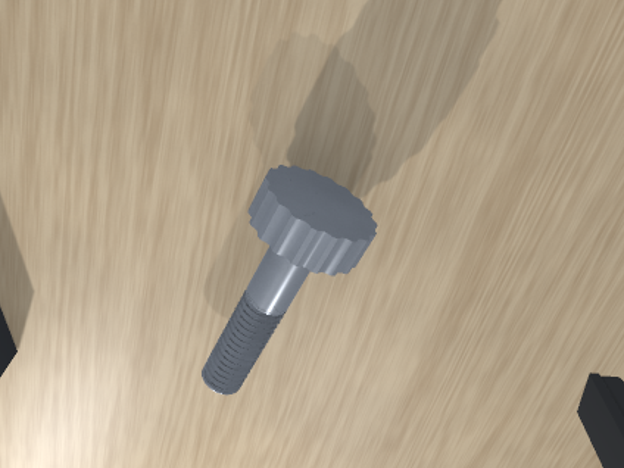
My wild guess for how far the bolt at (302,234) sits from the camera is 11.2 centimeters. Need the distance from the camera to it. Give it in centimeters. 21.1 centimeters.
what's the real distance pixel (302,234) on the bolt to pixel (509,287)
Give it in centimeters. 11.8 centimeters.
